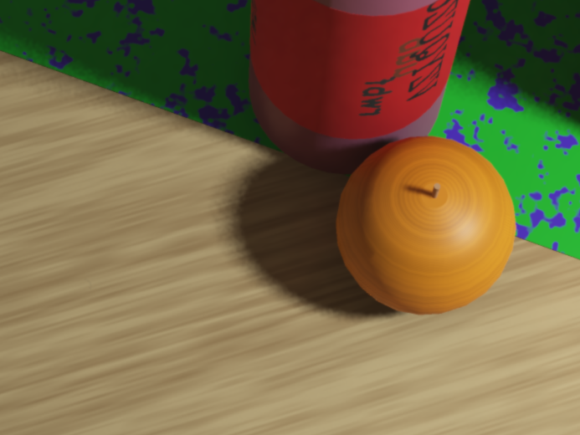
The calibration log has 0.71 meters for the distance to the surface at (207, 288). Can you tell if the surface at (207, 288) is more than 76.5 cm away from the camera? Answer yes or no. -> No
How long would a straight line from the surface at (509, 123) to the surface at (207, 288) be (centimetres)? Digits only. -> 13.8
